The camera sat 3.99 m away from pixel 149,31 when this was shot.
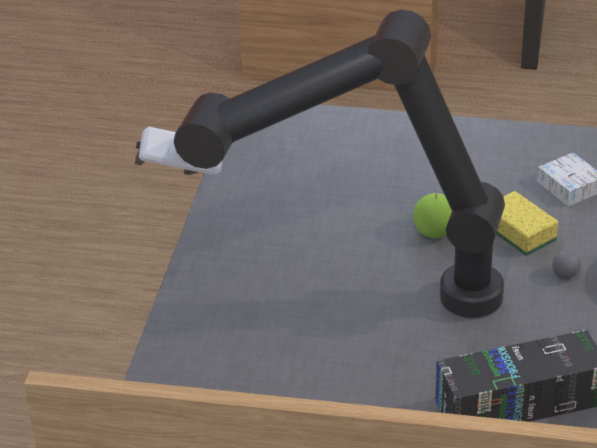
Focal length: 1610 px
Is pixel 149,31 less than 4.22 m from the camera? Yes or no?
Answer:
yes
